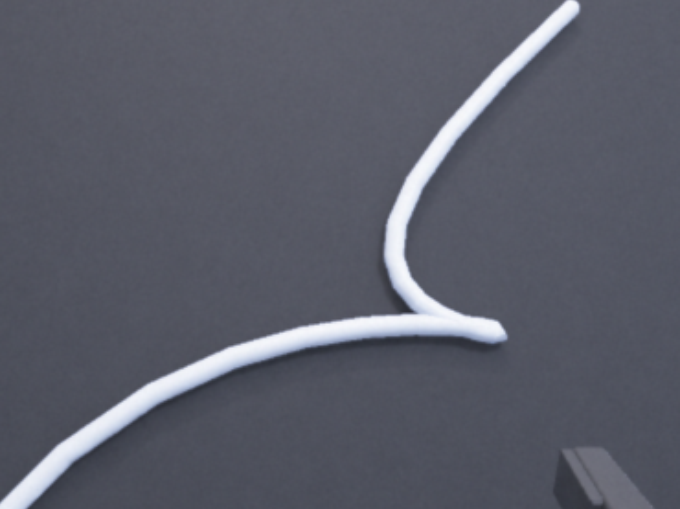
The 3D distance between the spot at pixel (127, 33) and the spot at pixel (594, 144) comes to 18.9 cm.
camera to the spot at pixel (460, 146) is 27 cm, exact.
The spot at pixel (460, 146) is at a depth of 27 cm.
